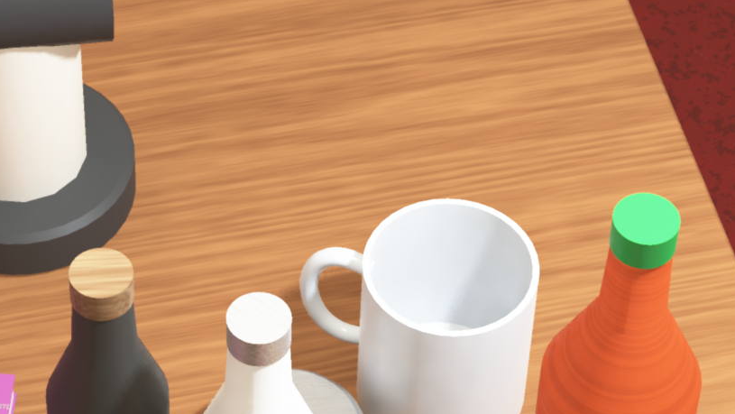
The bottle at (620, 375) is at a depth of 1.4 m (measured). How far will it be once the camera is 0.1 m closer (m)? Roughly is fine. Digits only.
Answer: 1.3
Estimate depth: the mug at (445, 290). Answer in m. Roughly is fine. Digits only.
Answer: 1.7
